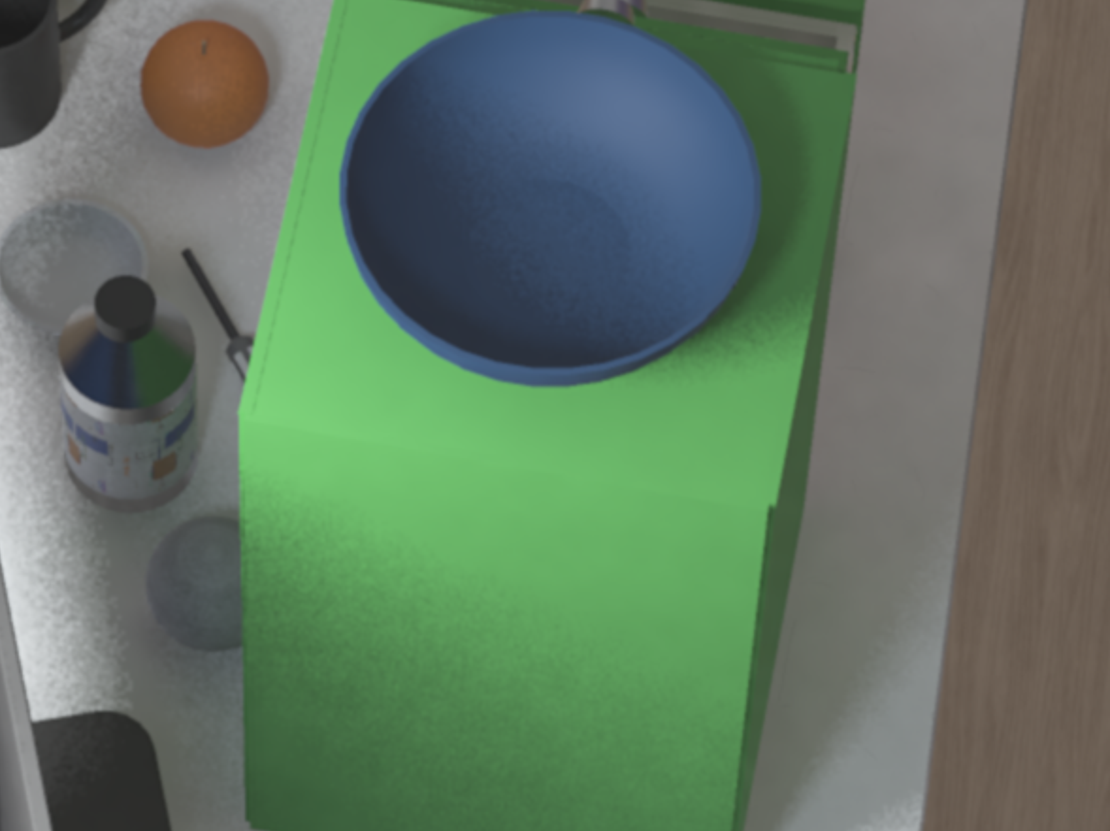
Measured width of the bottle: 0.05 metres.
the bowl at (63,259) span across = 0.06 metres
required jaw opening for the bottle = 0.05 metres
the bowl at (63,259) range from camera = 2.93 metres
